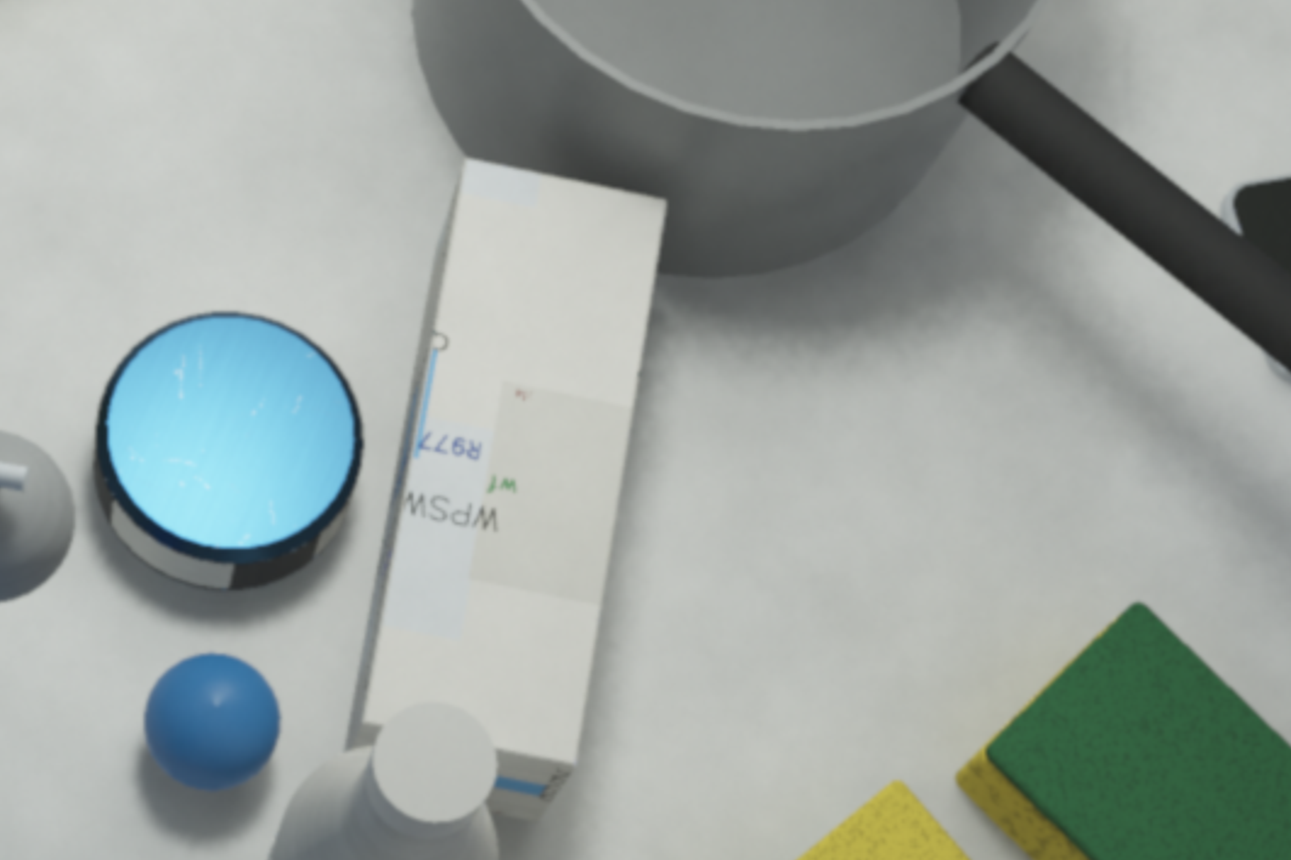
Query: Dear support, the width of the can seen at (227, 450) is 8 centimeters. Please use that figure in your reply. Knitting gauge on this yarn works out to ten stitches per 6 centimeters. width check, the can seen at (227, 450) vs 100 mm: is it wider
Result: no
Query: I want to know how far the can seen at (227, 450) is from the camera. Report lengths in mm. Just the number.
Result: 921
